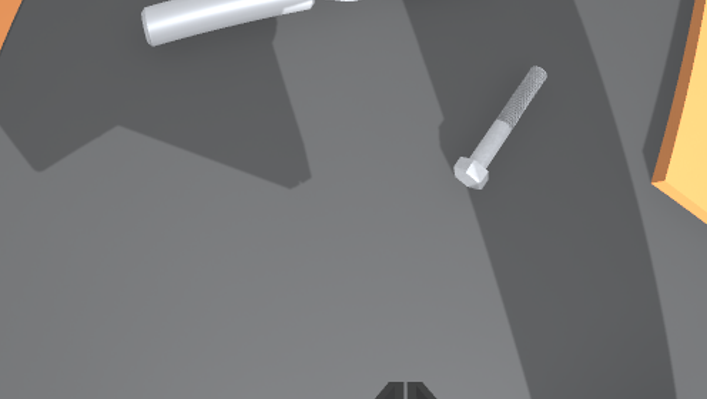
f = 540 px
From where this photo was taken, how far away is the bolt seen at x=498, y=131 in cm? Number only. 13
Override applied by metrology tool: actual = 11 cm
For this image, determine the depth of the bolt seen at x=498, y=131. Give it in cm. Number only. 11
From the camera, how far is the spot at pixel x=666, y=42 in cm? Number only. 13
